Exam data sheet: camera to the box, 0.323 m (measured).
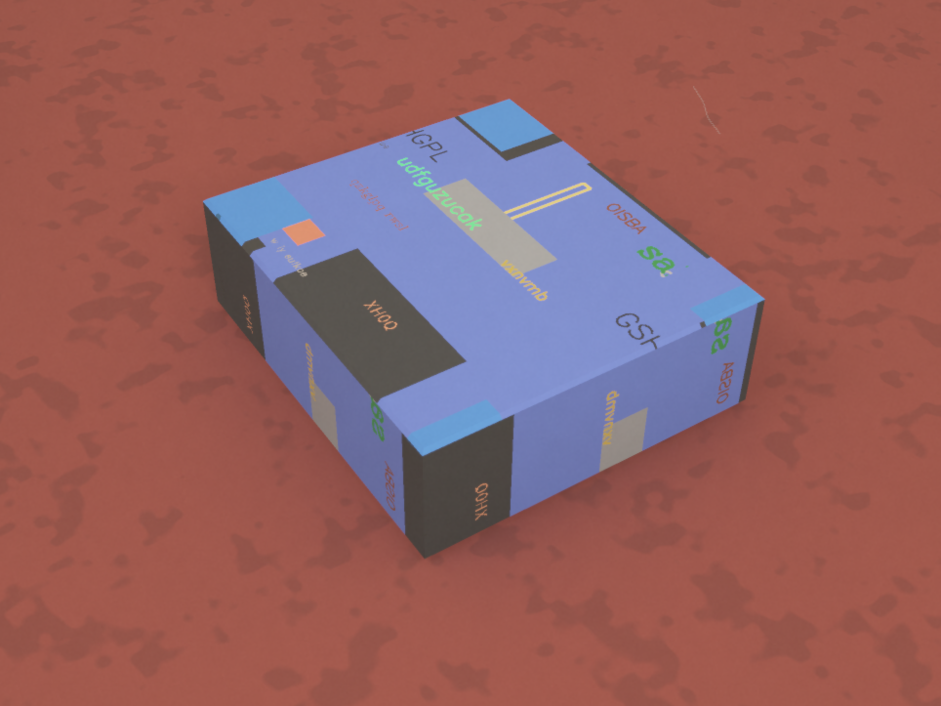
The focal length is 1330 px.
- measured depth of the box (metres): 0.323
